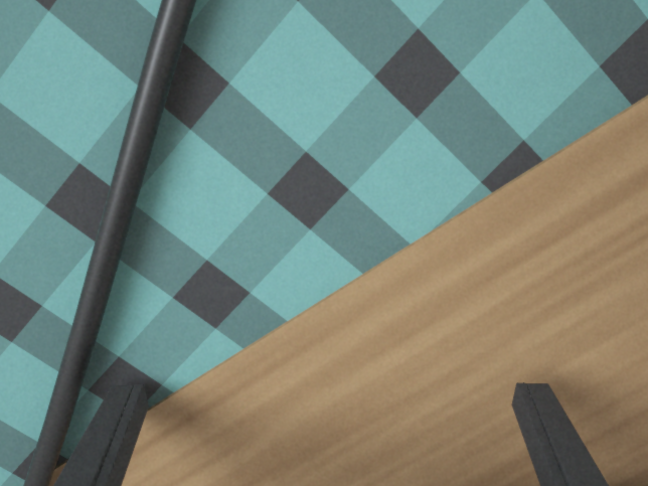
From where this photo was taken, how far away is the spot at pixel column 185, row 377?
about 14 cm
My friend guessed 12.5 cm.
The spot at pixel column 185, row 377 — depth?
about 14 cm
